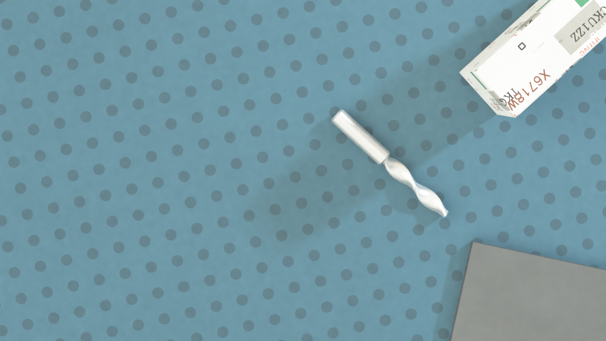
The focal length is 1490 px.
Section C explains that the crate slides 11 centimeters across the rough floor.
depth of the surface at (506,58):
71 centimeters
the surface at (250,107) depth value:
78 centimeters
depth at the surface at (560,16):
71 centimeters
